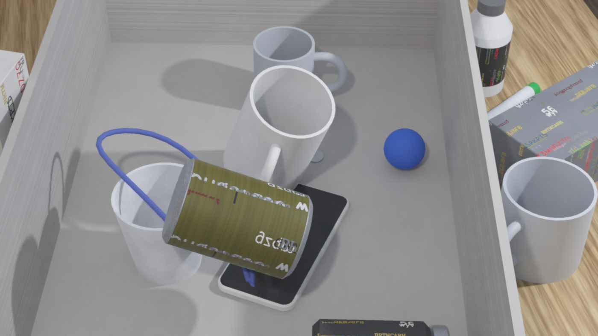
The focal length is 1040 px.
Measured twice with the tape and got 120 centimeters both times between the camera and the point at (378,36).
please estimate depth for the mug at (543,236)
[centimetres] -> Around 90.5 centimeters.
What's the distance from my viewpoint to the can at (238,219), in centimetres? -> Around 81.1 centimeters.
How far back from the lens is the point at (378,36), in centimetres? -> 120 centimeters.
